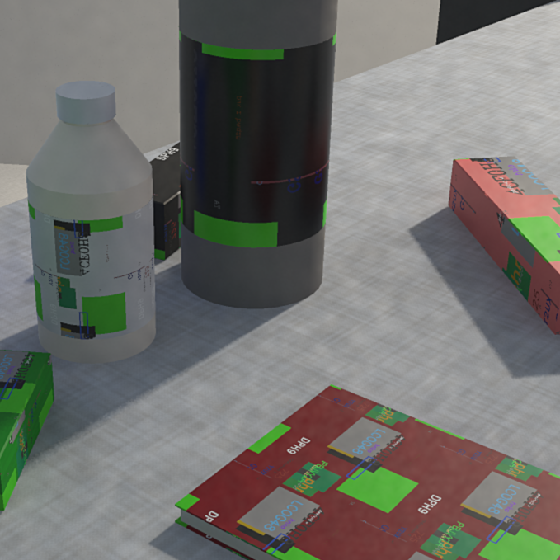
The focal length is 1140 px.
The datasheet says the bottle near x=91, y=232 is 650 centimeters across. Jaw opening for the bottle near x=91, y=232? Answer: I think there's been a mix-up: it looks like 6.3 centimeters, not 650 centimeters.
